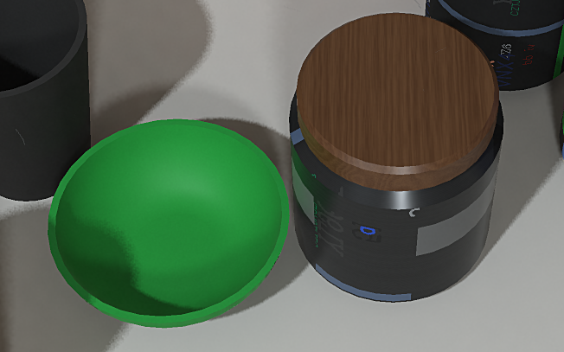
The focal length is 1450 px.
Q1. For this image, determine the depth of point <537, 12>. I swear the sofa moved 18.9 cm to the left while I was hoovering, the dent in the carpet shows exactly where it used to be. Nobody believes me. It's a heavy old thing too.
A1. About 60 cm

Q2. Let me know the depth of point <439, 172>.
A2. About 52 cm

